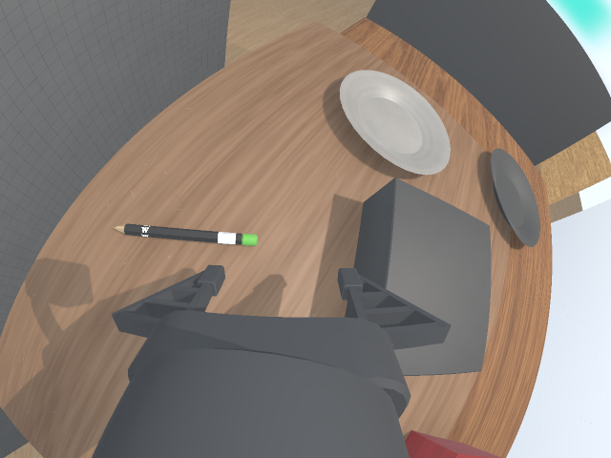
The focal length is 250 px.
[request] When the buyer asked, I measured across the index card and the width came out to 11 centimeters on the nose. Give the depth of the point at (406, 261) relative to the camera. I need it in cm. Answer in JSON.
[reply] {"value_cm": 14.2}
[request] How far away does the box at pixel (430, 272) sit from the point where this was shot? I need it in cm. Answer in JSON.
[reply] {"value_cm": 14.6}
